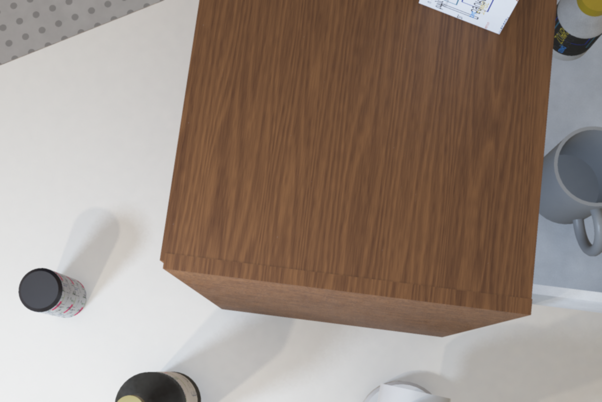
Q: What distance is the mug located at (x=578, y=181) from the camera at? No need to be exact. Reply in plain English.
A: The camera depth at the mug located at (x=578, y=181) is 35 inches.
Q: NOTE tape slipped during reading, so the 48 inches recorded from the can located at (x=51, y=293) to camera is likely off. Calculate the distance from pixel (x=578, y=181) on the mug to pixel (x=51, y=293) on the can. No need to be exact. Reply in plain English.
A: Pixel (x=578, y=181) on the mug and pixel (x=51, y=293) on the can are 25 inches apart.
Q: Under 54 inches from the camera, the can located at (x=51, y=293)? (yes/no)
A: yes
